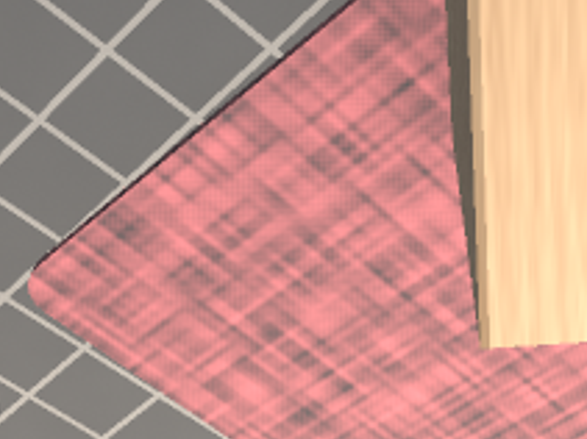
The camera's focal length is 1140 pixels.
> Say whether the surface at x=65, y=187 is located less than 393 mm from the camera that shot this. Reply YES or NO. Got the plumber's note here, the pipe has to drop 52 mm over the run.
YES.
